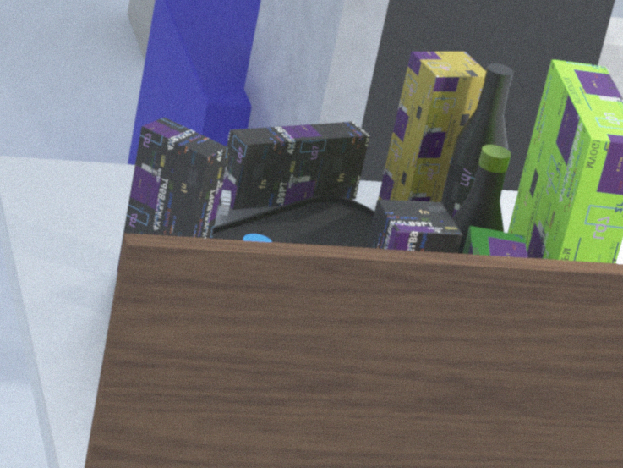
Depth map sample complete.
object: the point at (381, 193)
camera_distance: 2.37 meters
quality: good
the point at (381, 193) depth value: 2.37 meters
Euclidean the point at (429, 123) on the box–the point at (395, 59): 1.21 meters
